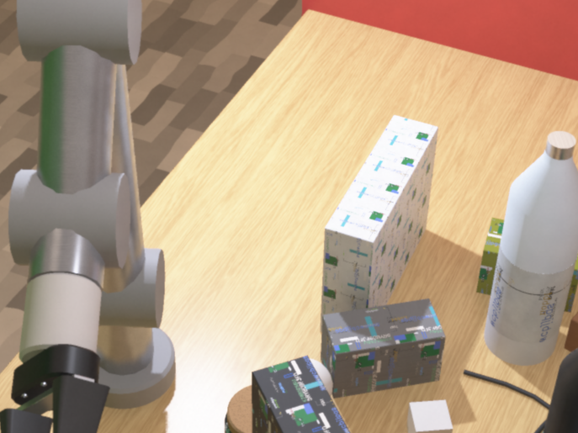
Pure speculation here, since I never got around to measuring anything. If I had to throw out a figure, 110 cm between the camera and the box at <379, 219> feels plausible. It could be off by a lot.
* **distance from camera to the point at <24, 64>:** 329.3 cm
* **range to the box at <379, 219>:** 140.6 cm
